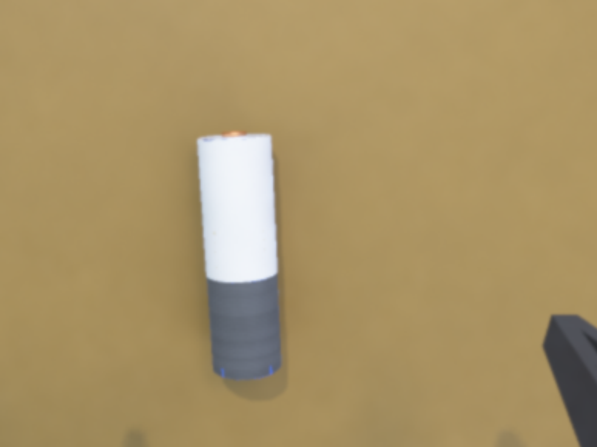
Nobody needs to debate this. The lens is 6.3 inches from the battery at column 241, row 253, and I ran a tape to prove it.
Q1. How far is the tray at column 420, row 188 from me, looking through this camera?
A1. It's 7 inches away.

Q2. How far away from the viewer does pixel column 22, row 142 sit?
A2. 6.6 inches from the camera.

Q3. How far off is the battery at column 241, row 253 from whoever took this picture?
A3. 6.3 inches, as you mentioned.

